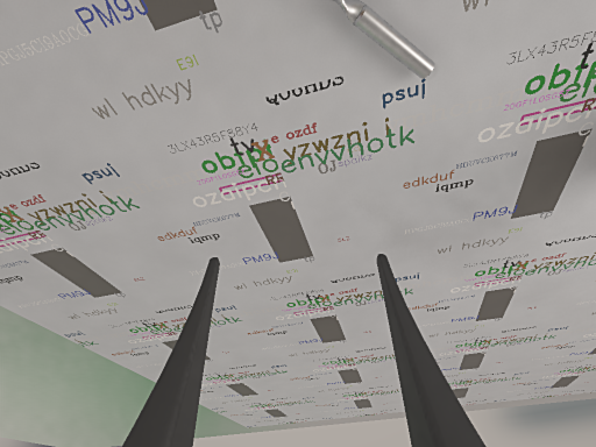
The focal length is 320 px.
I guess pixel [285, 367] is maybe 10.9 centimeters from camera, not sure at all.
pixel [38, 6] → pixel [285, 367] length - 51.5 centimeters.
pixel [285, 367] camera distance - 52.4 centimeters.
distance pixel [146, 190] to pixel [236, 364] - 37.1 centimeters.
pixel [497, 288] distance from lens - 35.9 centimeters.
